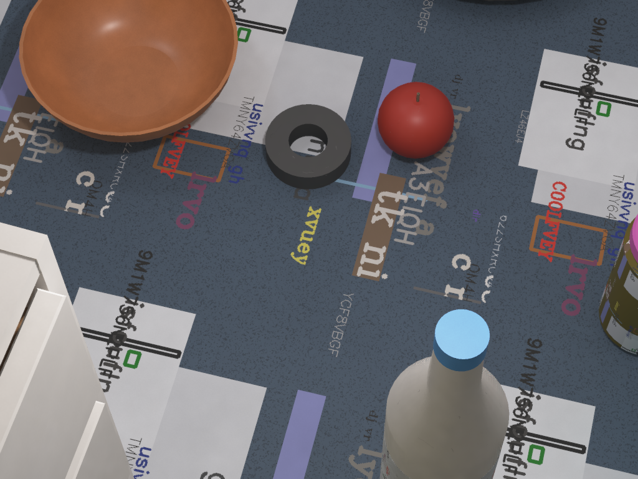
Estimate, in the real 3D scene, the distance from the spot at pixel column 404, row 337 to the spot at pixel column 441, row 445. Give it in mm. 262
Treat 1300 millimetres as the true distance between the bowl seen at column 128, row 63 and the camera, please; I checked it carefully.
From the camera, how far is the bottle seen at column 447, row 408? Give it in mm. 891
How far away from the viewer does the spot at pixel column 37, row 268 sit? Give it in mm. 573
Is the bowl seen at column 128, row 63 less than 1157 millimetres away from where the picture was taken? nope
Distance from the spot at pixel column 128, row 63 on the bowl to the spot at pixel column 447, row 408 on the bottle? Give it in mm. 543
